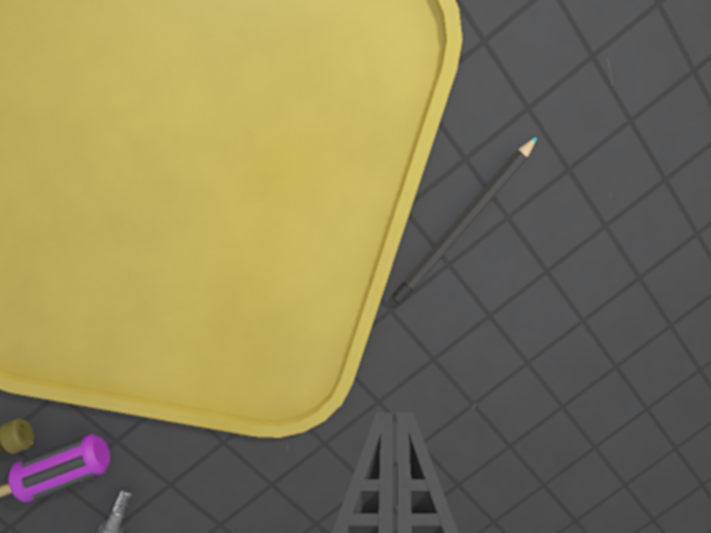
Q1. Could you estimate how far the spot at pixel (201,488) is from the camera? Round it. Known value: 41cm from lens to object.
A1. 41cm

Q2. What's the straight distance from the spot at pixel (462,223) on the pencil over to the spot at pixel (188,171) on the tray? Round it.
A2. 16cm

